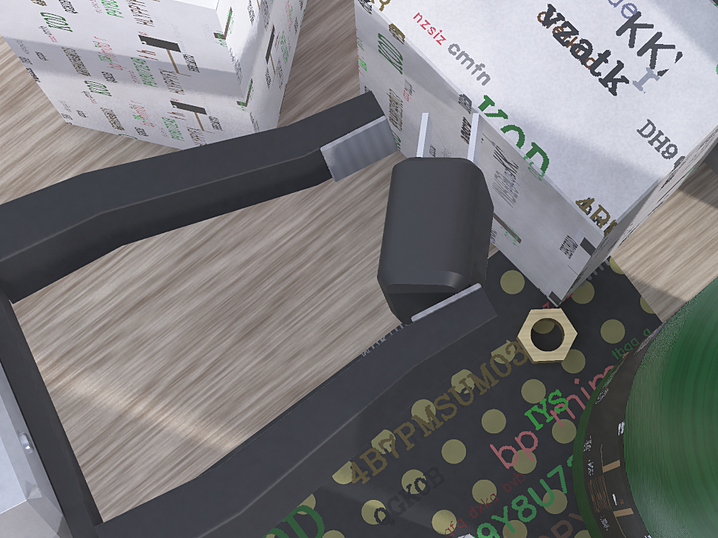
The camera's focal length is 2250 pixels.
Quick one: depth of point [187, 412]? ~70.3 cm.
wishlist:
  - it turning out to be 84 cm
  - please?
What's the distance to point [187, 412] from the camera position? ~70.3 cm.
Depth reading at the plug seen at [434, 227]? ~52.8 cm.
